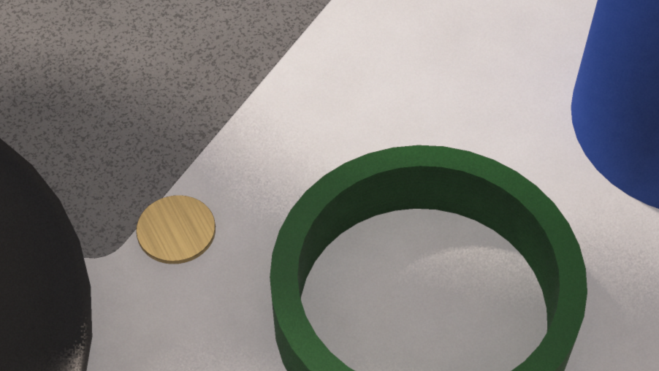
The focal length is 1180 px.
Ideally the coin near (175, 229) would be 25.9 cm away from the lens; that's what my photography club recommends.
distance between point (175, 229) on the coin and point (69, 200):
3.7 cm.
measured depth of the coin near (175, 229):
37.5 cm.
